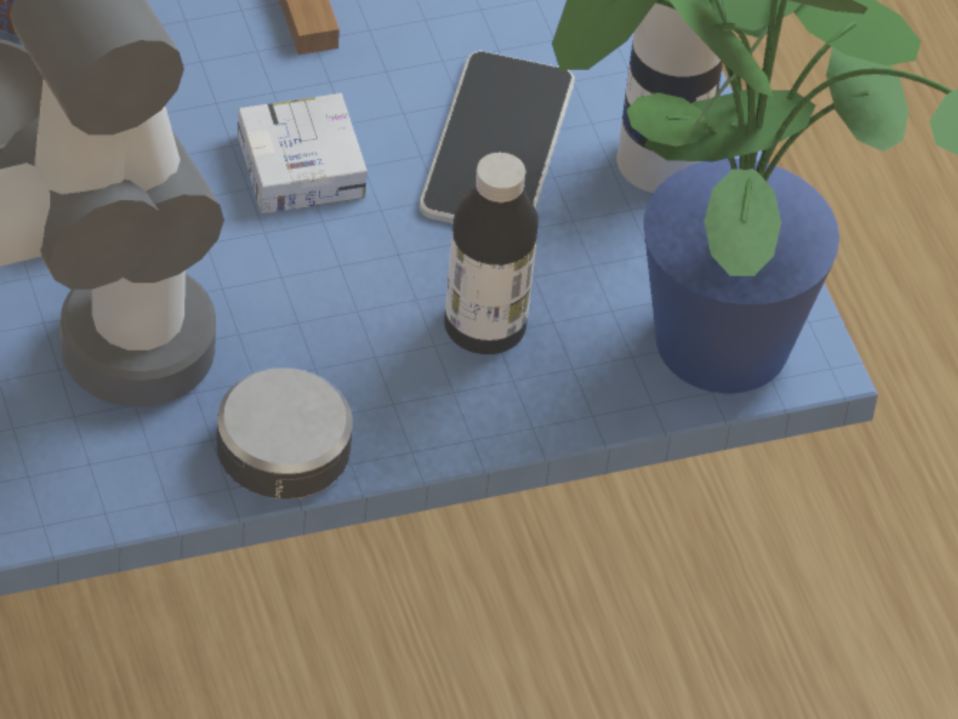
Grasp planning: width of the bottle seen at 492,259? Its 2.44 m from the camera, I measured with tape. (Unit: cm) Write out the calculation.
Depth = 244.0 cm (given)
Edges: (450, 249), (534, 257)
Span in the image = √((534 − 450)² + (257 − 249)²) = 84 px
Focal length ≈ 4480 px
Real span = depth × span in the image ÷ focal length = 244.0 × 84 ÷ 4480 = 4.6 cm
